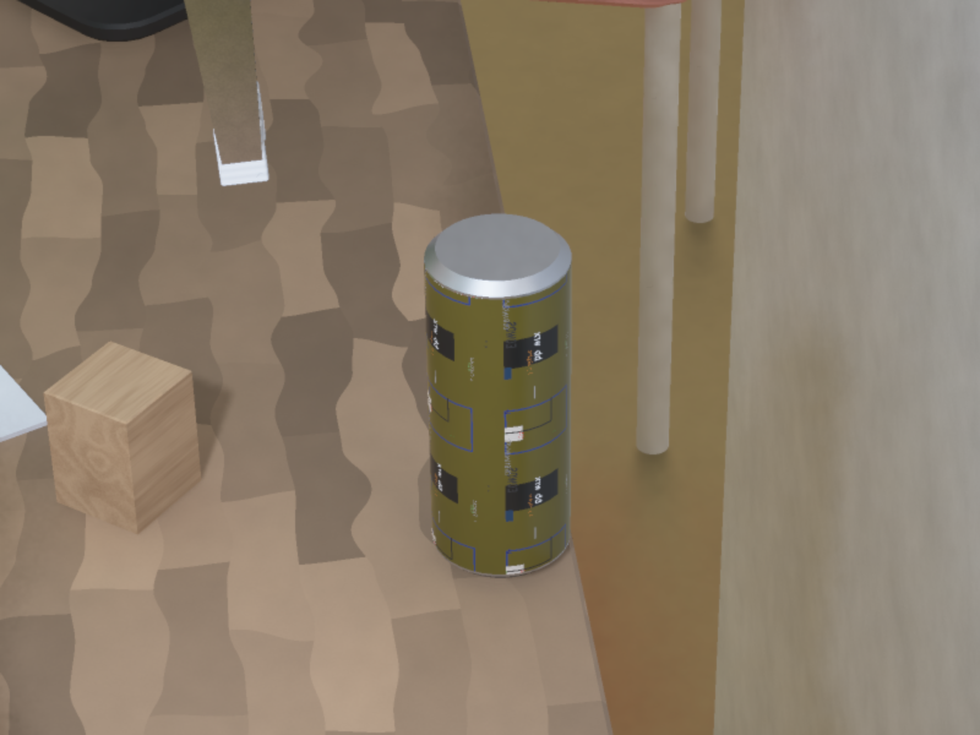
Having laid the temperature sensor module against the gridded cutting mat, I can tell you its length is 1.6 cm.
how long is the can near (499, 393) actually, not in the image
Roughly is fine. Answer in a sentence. It measures roughly 14 cm.
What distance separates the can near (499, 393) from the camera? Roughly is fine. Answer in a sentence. It's 103 cm away.
